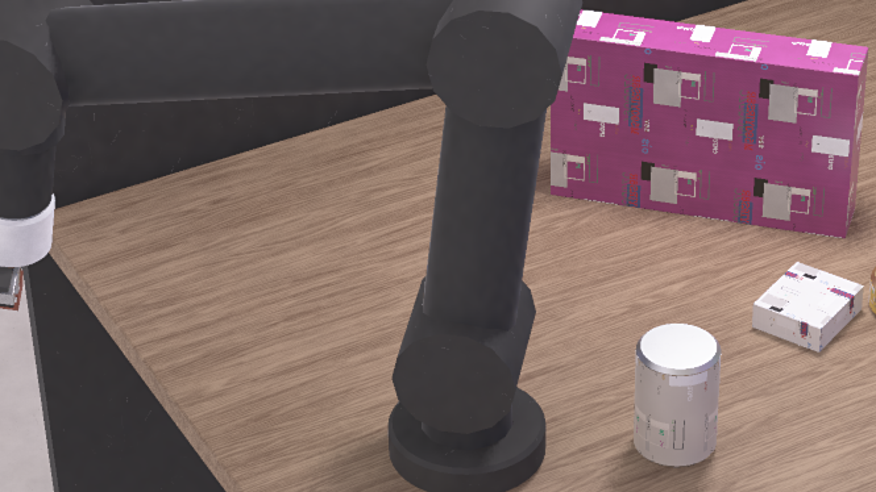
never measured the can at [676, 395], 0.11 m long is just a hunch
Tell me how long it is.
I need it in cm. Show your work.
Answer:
Depth: about 233.4 cm
Endpoints: (675, 466), (678, 324)
Size in the image = sqrt((678 - 675)^2 + (466 - 324)^2) = 142 px
Focal length: about 2650 px
Actual size = depth * size in the image / focal length = 233.4 * 142 / 2650 = 12.5 cm
